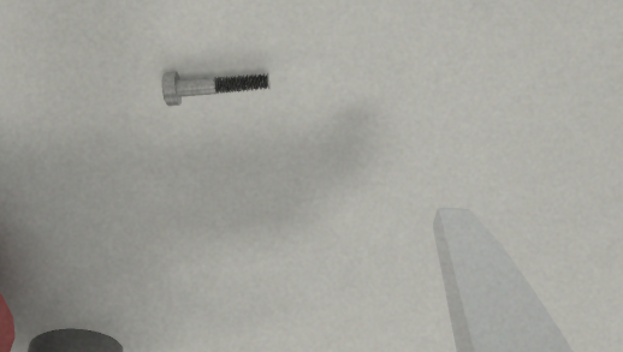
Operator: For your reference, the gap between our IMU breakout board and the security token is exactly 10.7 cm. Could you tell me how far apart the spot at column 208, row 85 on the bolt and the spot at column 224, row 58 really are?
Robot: 0.9 cm
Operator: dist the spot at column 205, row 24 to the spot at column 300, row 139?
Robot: 5.3 cm
